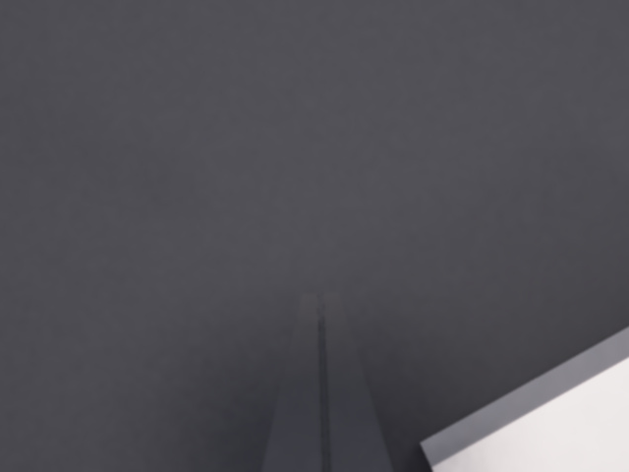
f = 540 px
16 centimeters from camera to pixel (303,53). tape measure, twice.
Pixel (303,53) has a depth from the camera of 16 centimeters.
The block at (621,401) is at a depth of 11.1 centimeters.
